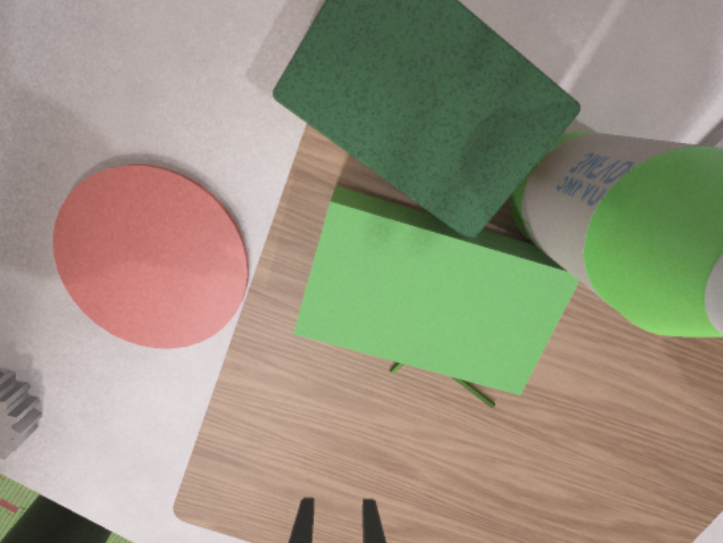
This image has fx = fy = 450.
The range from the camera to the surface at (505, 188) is 16 cm.
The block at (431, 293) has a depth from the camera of 17 cm.
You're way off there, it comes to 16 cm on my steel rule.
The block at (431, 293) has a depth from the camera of 16 cm.
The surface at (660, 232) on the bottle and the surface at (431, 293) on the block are 7 cm apart.
